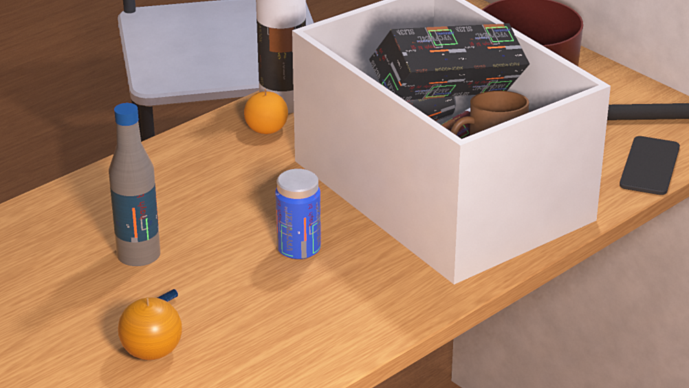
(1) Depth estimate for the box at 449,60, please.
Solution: 7.3 feet or so.
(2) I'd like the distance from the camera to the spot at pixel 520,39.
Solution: Somewhere near 7.6 feet.
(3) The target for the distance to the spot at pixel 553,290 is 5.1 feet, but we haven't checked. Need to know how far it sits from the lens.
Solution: Somewhere near 10 feet.
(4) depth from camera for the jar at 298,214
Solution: 7.2 feet from the camera.
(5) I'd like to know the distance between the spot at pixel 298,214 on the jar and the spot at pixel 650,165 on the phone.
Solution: Straight line: 1.9 feet.
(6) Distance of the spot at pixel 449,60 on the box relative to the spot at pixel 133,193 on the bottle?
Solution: Roughly 1.5 feet in a straight line.
